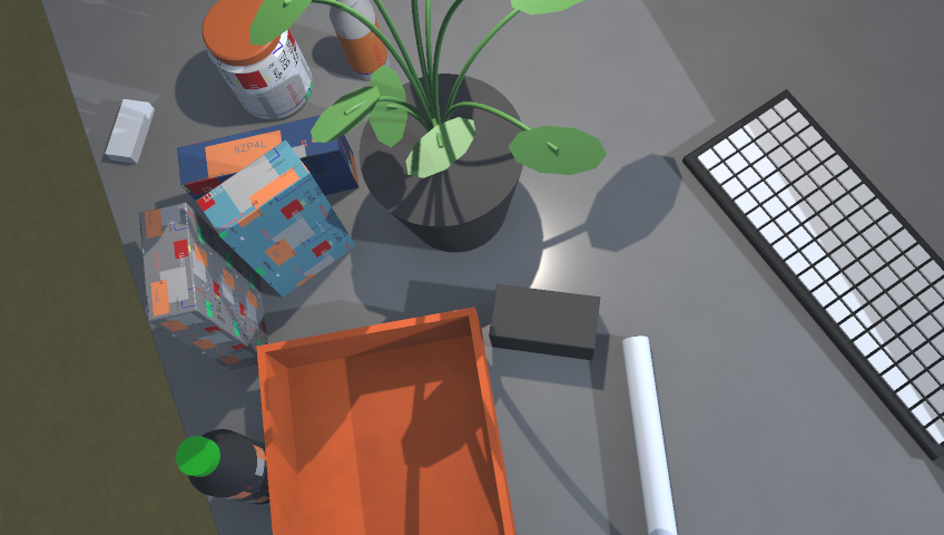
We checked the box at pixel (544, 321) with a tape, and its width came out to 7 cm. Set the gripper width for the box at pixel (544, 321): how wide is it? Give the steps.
Physical span = 7.0 cm (as stated)
So the width is 7.0 cm.
